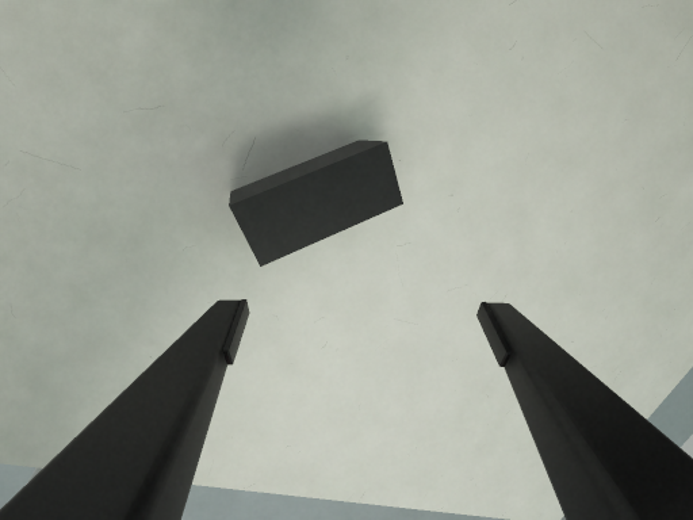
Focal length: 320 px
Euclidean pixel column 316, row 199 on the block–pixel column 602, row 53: 290 millimeters
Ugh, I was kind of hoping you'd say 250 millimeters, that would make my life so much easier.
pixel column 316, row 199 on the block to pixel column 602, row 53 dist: 290 millimeters
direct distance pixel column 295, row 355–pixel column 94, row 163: 204 millimeters
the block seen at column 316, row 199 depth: 194 millimeters
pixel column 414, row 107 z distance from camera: 245 millimeters
